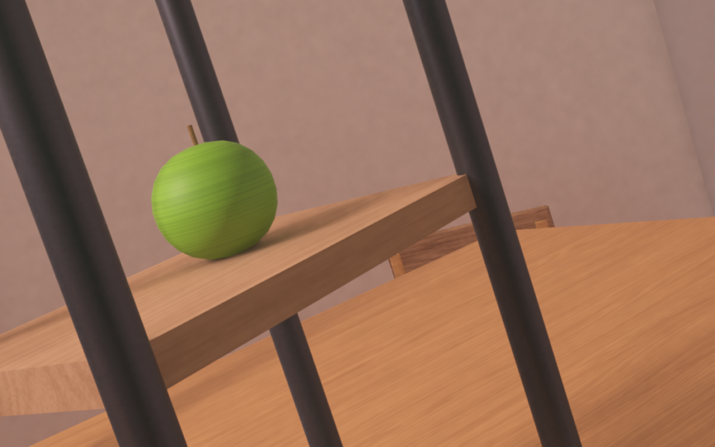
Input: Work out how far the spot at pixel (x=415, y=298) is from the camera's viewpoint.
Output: 133.8 cm
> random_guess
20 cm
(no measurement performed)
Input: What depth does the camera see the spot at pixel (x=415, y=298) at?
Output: 133.8 cm
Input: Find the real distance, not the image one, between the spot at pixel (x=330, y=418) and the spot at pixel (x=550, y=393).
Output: 16.7 cm
